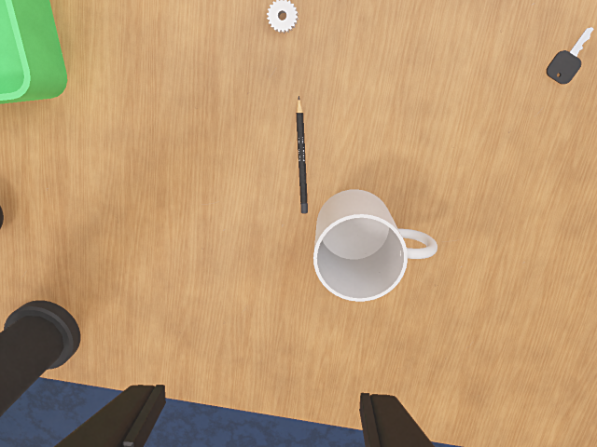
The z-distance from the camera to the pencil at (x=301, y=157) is 18.6in.
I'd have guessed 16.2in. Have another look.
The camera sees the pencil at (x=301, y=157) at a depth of 18.6in.
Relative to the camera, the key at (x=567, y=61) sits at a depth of 17.1in.
